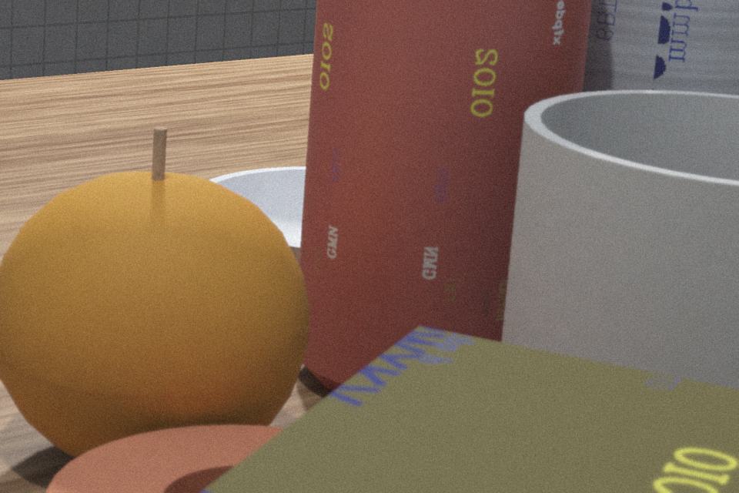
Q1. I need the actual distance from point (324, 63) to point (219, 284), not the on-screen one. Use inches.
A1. 3

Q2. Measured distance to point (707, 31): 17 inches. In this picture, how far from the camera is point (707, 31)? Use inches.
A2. 17

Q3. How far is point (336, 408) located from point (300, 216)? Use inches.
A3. 11.8

